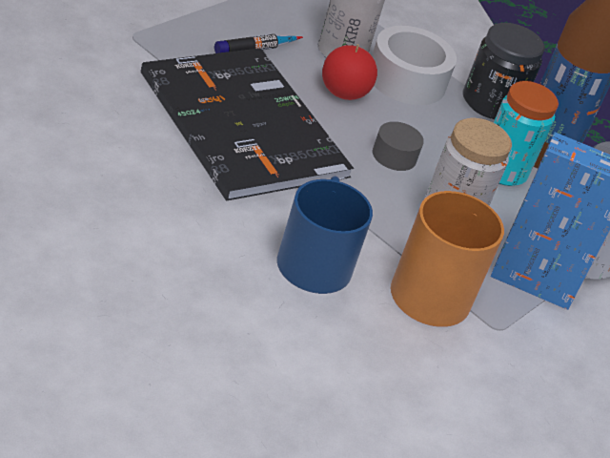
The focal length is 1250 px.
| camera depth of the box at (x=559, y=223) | 1.292 meters |
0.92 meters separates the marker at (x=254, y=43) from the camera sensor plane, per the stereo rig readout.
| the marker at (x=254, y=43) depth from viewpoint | 0.92 meters |
